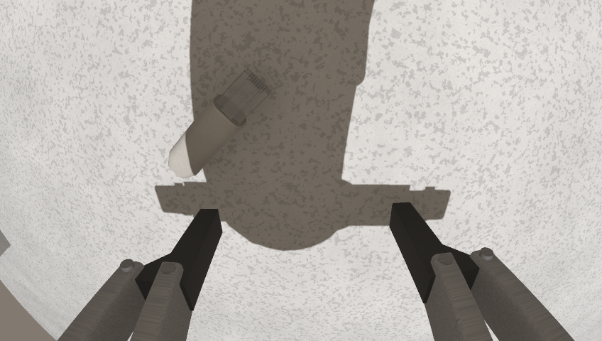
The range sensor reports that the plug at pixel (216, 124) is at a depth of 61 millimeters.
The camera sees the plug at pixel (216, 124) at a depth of 61 millimeters.
